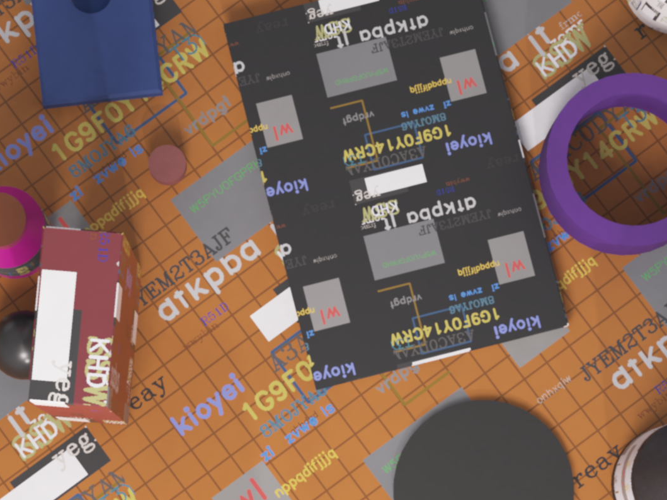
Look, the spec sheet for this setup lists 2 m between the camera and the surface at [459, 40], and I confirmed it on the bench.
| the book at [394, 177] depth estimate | 2 m |
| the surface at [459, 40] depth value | 2 m |
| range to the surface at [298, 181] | 2 m |
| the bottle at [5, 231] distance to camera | 1.9 m |
